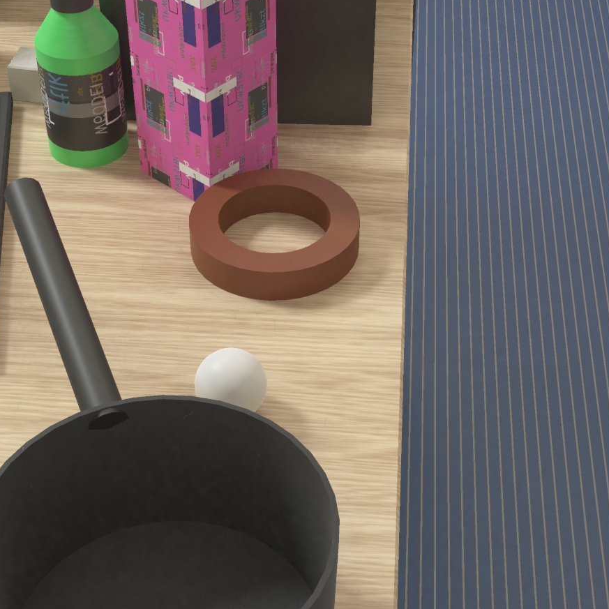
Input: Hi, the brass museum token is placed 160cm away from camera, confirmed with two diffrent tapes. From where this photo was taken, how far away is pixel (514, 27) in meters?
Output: 2.781 metres
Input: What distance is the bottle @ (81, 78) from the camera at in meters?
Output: 0.96 metres
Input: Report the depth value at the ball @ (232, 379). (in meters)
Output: 0.786 metres
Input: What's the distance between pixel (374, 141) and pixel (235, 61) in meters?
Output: 0.162 metres
